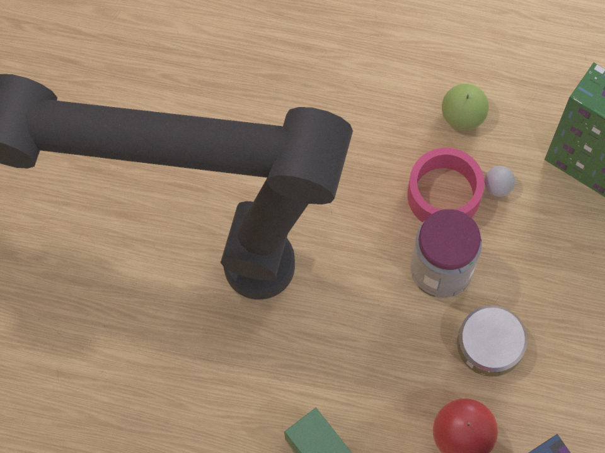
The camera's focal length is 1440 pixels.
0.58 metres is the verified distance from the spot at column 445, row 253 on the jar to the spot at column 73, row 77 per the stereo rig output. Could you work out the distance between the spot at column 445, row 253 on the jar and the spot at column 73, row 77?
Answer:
0.58 metres.
